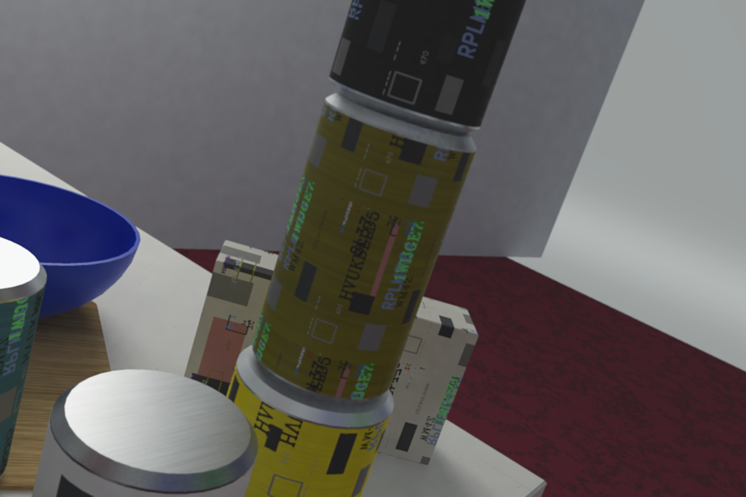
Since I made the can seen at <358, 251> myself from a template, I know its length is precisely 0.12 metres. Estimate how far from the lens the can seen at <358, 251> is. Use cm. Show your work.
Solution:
Real size: about 12.0 cm, as given
Edge pixels: (314, 398), (402, 120)
Apparent size = sqrt((402 - 314)^2 + (398 - 120)^2) = 292 px
Focal length: about 790 px
Distance from the camera = focal length * real size / apparent size = 790 * 12.0 / 292 = 32.5 cm
